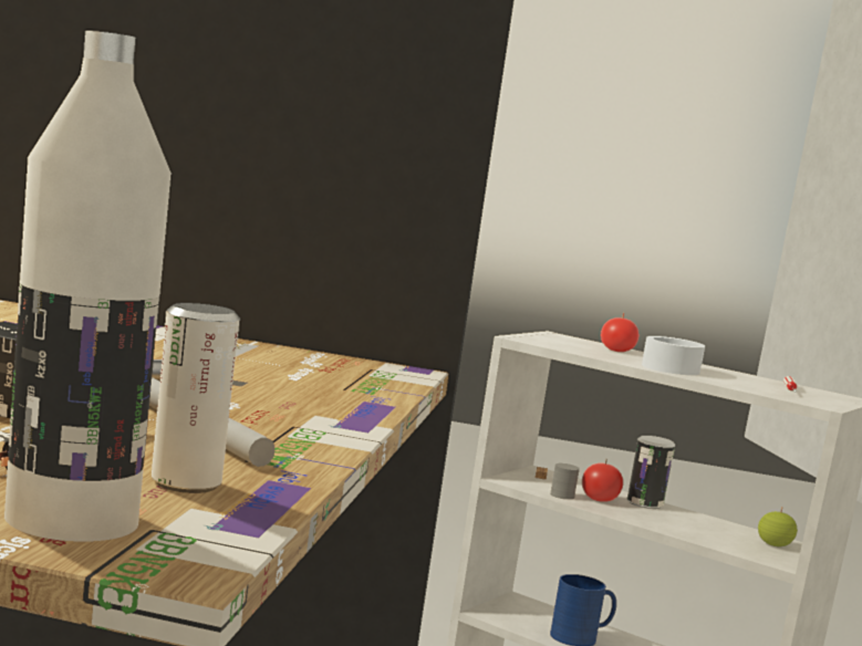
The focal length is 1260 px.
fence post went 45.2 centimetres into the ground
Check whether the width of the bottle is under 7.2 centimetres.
No
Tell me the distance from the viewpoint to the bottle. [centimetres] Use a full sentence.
The range from the camera to the bottle is 76.2 centimetres.
